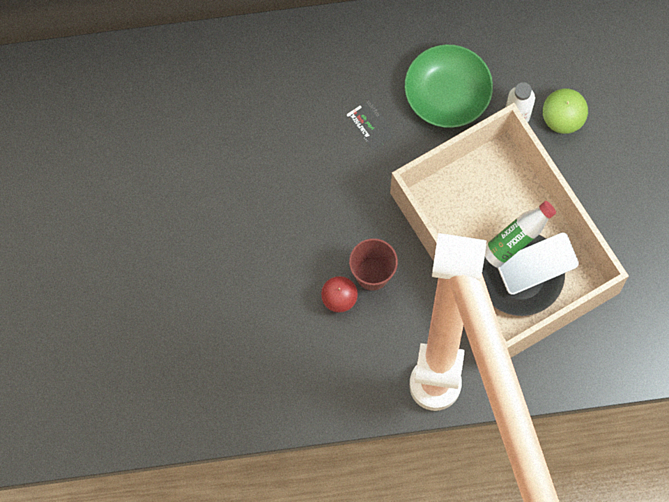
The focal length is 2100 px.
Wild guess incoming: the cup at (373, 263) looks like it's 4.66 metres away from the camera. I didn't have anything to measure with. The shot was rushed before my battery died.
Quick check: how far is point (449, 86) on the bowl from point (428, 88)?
0.04 metres
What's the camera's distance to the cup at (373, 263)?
3.84 metres
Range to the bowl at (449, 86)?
3.94 metres
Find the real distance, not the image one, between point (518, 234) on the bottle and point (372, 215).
0.3 metres
